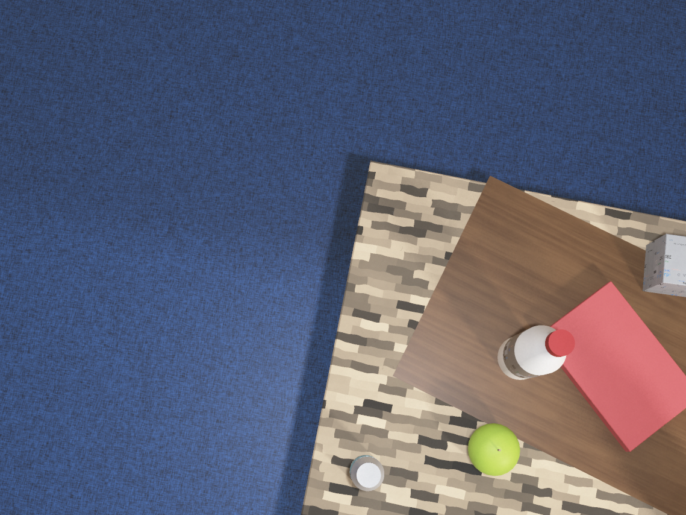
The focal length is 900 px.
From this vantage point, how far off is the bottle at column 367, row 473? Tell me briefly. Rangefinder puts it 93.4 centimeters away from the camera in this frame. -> 93.4 centimeters from the camera.
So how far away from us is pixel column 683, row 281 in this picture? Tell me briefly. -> It's 99.9 centimeters away.
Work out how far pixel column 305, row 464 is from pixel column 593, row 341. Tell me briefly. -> It comes to 67.8 centimeters.
